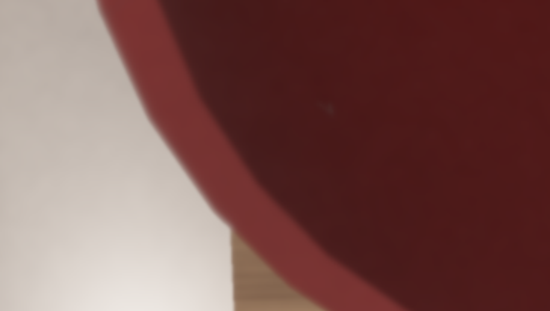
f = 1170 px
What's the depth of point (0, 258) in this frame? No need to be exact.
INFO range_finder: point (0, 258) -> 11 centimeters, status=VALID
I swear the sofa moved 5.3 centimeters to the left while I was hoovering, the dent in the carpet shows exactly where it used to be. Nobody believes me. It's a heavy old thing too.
11 centimeters
